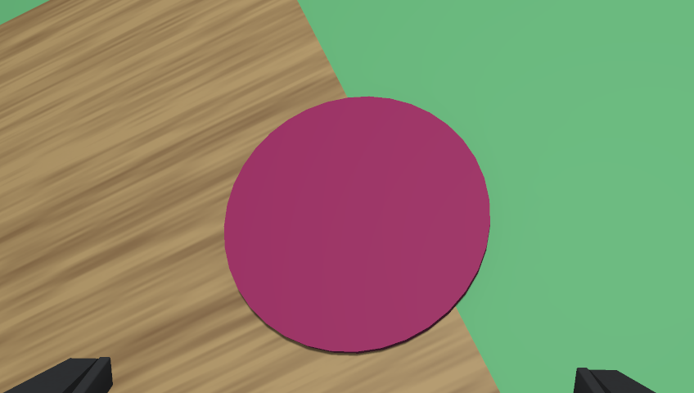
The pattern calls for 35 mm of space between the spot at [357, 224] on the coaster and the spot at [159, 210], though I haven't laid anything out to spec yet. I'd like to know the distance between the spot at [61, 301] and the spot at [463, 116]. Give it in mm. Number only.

160

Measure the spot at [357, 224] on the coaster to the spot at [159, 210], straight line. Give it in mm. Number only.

77

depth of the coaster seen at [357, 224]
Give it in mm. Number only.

200

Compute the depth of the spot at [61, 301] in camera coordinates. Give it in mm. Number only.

216

